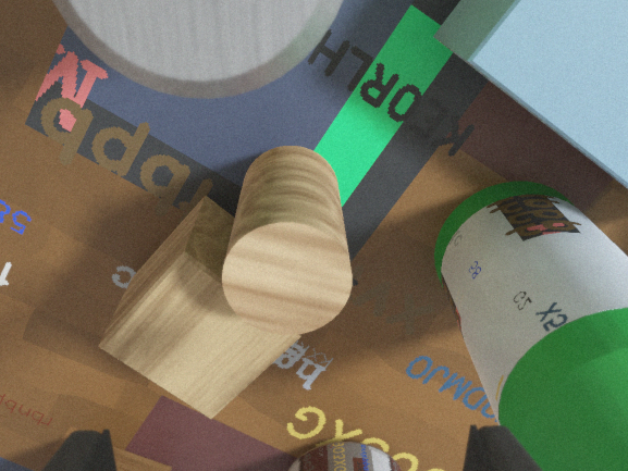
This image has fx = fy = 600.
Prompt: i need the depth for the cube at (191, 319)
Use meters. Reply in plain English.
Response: Estimated at 0.219 m.

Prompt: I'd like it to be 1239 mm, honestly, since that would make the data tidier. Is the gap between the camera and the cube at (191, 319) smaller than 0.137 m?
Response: no

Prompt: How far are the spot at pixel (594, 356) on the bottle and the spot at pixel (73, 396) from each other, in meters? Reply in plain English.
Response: Roughly 0.249 m in a straight line.

